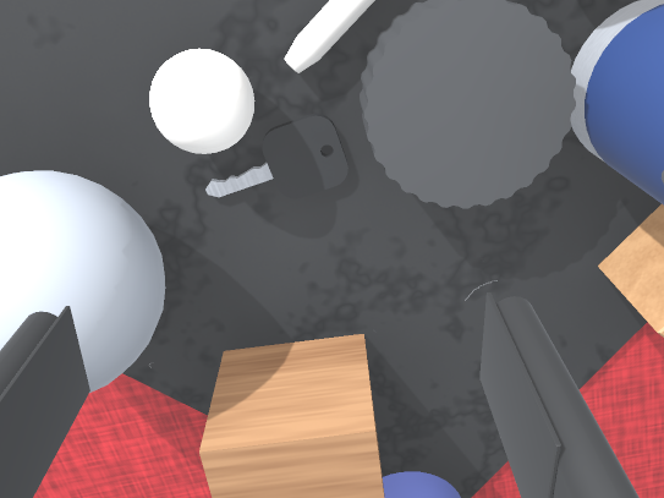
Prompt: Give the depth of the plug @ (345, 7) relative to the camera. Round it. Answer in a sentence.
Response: The depth of the plug @ (345, 7) is 0.18 m.

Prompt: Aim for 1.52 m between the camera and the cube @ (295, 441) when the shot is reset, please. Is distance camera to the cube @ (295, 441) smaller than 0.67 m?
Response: Yep.

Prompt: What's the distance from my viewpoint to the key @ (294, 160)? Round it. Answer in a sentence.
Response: The range from the camera to the key @ (294, 160) is 0.2 m.

